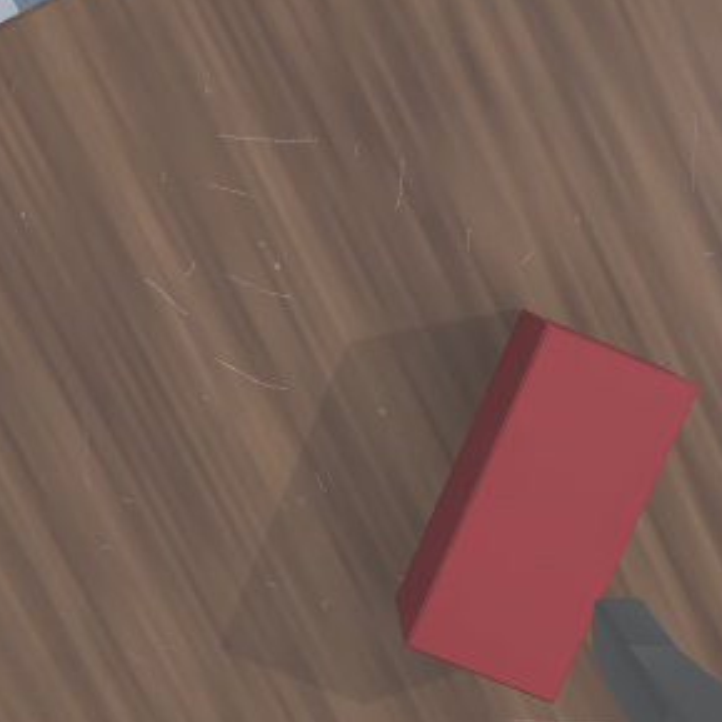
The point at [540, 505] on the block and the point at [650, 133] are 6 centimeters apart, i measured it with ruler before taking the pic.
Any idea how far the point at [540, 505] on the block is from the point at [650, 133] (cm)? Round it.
6
